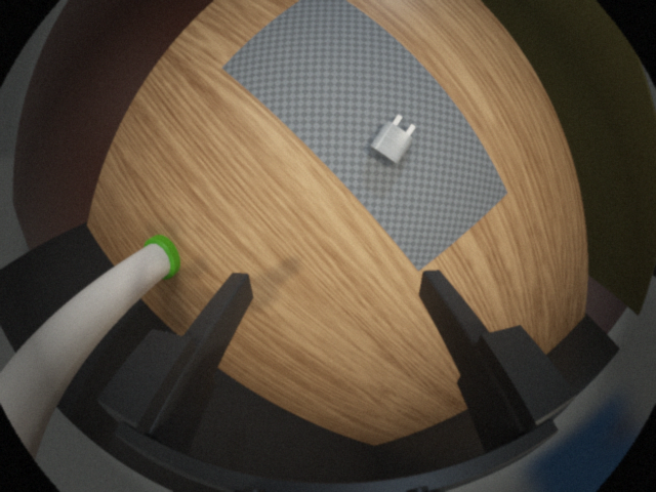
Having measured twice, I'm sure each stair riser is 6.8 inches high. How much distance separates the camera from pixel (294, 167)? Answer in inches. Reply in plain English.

Roughly 12 inches.

